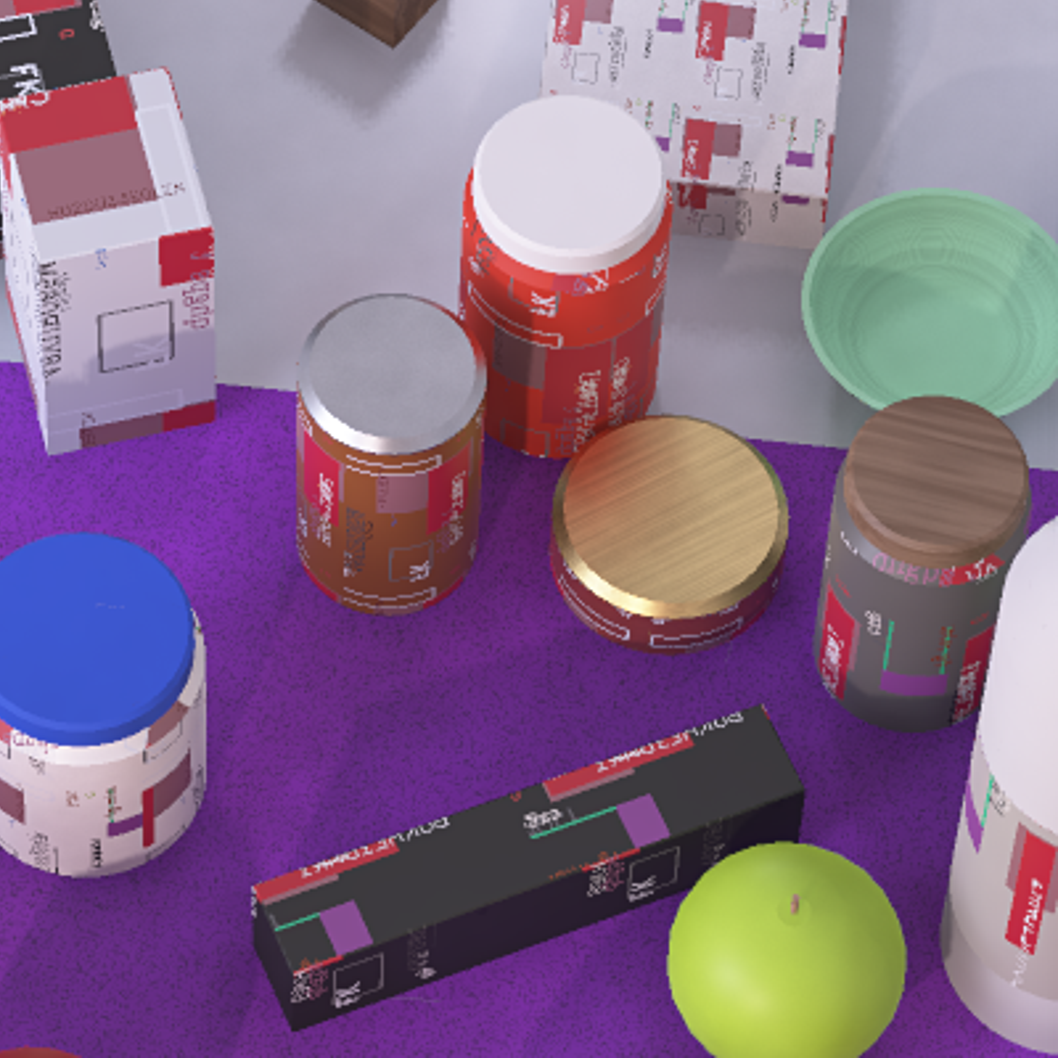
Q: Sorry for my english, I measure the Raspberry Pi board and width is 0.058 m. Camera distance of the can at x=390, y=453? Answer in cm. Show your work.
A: True span ≈ 6.4 cm
Opposite edges: (297, 454), (480, 454)
Span in pixels = 480 − 297 = 183 px
Focal length ≈ 6840 px
Depth = focal length × true span / span in pixels = 6840 × 6.4 / 183 = 239.2 cm
